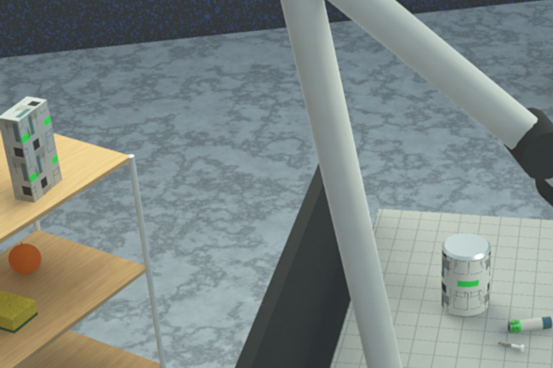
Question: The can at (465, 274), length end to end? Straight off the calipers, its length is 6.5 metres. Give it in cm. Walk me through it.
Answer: 6.5 metres can't be right, so I'll go by the picture.
Depth ~ 184.9 cm
Endpoints: (464, 316), (466, 233)
Span in the image = sqrt((466 - 464)**2 + (316 - 233)**2) = 83 px
Focal length ~ 1220 px
Actual span = depth * span in the image / focal length = 184.9 * 83 / 1220 = 12.6 cm
